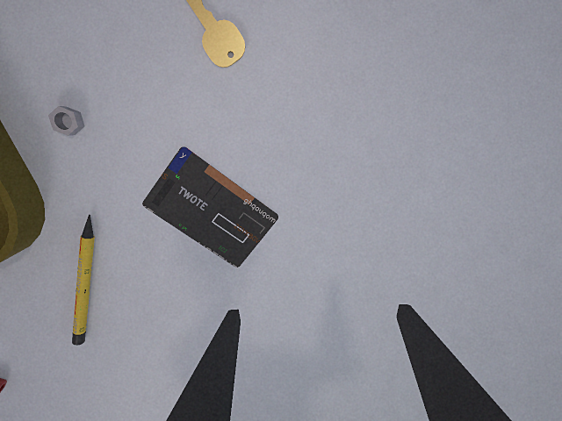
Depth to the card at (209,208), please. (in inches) 9.1 inches
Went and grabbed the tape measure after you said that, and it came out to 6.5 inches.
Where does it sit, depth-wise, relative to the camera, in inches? 6.5 inches
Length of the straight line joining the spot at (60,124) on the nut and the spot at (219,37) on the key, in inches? 3.3 inches
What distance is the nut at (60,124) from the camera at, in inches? 5.8 inches
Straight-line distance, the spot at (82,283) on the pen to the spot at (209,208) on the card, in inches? 3.1 inches
